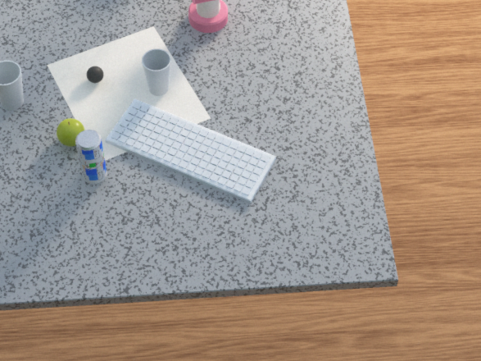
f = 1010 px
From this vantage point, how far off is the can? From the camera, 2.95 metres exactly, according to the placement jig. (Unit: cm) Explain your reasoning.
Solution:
Distance from the camera ≈ 295.0 cm (your figure)
So the depth is 295.0 cm.
